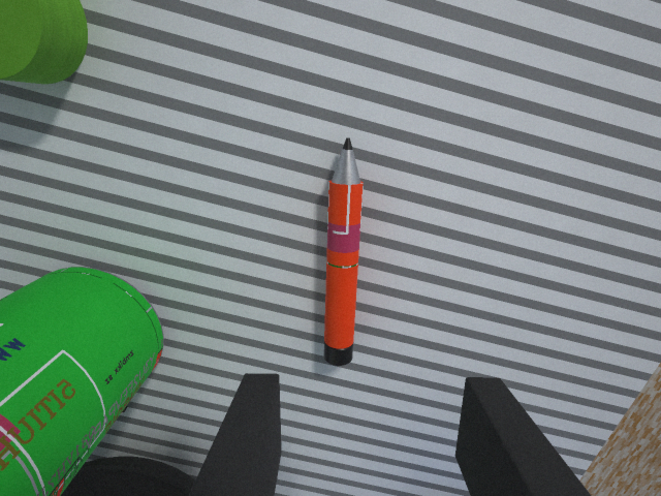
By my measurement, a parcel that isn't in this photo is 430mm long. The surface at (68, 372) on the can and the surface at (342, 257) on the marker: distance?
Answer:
About 114mm apart.
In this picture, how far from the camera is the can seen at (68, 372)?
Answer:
136mm, roughly.
